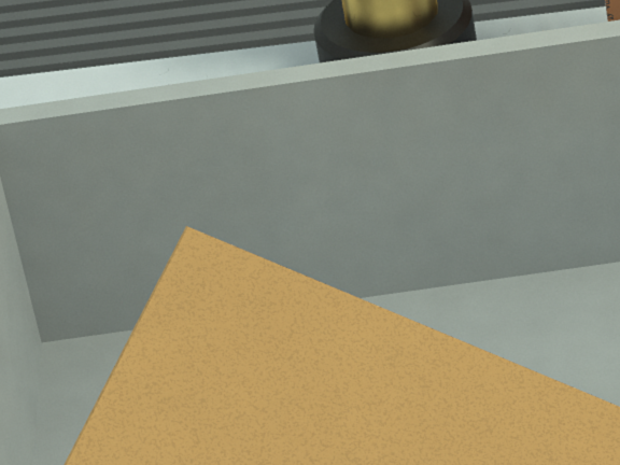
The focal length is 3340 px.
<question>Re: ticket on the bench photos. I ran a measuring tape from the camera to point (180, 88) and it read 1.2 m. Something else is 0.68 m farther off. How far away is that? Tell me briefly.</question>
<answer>It works out to 1.88 m.</answer>
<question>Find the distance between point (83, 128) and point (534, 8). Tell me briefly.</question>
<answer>I get 1.49 m.</answer>
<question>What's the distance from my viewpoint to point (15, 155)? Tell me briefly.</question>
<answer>That's 1.21 m.</answer>
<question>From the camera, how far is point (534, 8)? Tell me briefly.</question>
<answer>Depth: 2.66 m.</answer>
